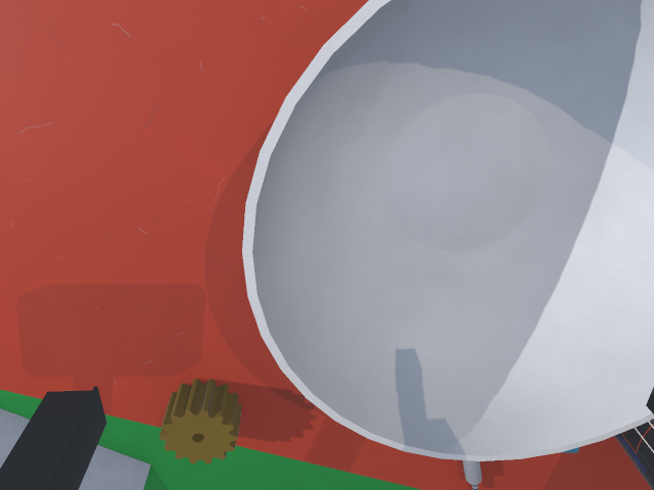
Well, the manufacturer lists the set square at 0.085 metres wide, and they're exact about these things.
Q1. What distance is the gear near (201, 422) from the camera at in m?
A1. 0.243 metres

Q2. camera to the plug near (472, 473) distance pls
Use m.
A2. 0.291 metres

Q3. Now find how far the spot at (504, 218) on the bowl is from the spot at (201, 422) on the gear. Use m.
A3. 0.176 metres

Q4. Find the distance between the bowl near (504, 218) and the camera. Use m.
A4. 0.221 metres

